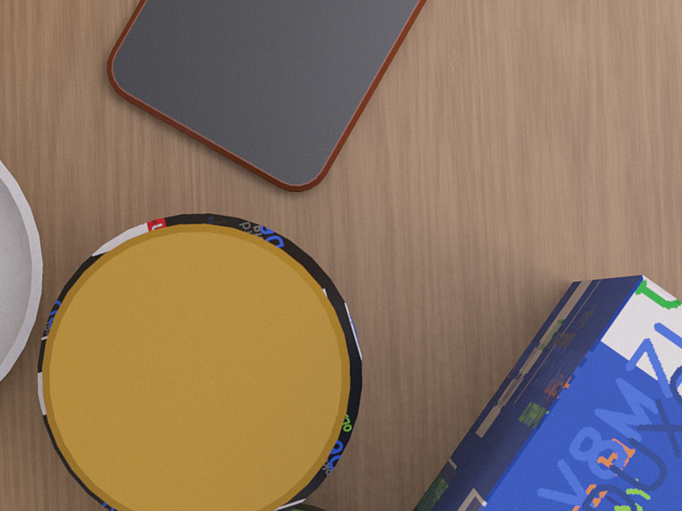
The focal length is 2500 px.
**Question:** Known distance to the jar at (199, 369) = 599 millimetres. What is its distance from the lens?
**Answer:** 599 millimetres.

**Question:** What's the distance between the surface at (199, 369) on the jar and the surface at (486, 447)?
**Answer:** 91 millimetres.

